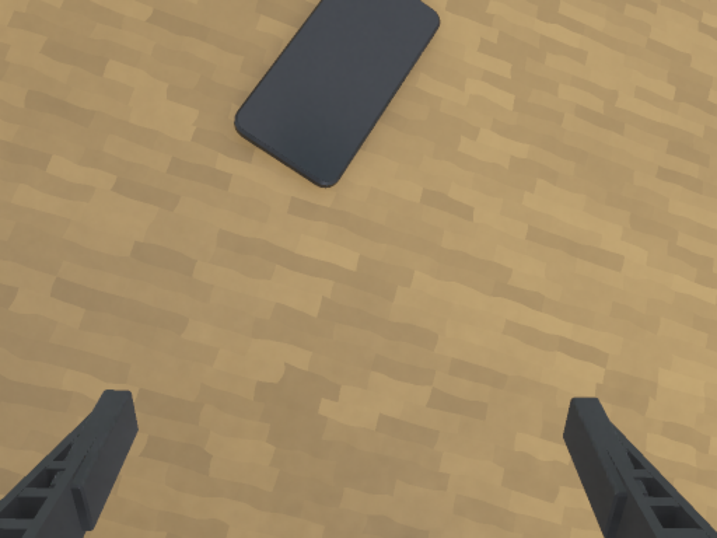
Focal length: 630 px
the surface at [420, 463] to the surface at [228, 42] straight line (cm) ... 28
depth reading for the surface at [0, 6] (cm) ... 36
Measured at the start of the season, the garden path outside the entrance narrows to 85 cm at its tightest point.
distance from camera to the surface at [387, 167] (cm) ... 40
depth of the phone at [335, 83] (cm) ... 39
